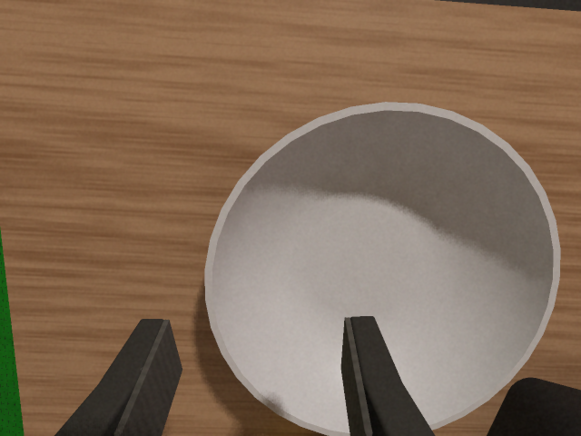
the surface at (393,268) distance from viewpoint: 17.8 cm
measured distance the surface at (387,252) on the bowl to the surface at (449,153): 5.6 cm
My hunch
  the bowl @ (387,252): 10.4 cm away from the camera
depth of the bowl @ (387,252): 17.6 cm
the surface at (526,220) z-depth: 14.8 cm
